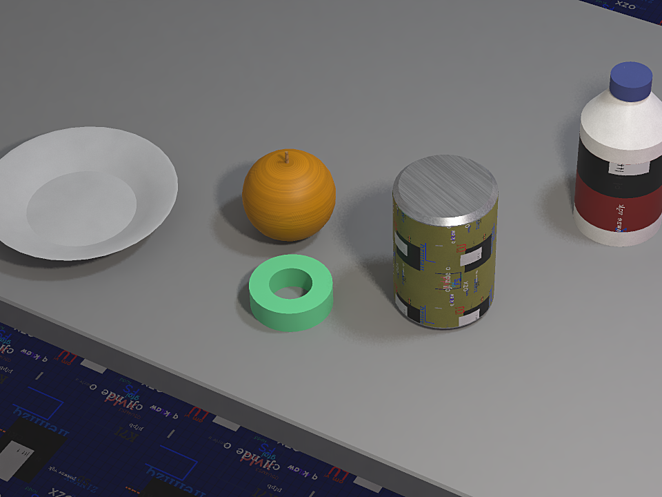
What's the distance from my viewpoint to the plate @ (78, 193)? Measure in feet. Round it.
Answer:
Approx. 5 ft.
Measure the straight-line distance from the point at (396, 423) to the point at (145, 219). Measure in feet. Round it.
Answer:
Approx. 1 ft.
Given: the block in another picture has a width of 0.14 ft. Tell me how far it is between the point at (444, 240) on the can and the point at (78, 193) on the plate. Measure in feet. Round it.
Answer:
Approx. 1 ft.
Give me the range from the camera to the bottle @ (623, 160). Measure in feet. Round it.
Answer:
Approx. 5 ft.
